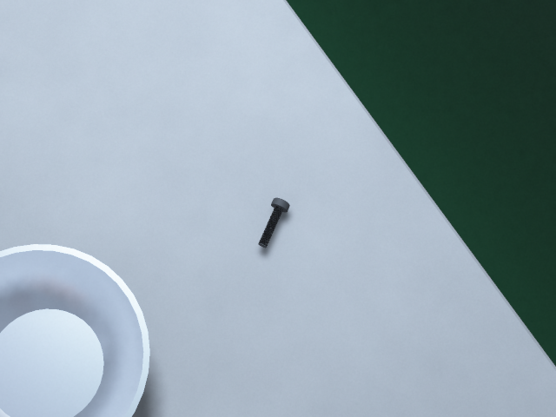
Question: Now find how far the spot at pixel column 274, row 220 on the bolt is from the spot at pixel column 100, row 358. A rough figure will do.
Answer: 4 in.

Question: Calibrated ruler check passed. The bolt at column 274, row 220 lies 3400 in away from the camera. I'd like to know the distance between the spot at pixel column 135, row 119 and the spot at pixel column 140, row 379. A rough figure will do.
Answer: 6 in.

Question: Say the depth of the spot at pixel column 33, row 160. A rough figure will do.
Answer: 21 in.

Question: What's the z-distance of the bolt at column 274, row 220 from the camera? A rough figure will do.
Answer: It looks closer to 20 in, so I'd double-check that 3400 in.

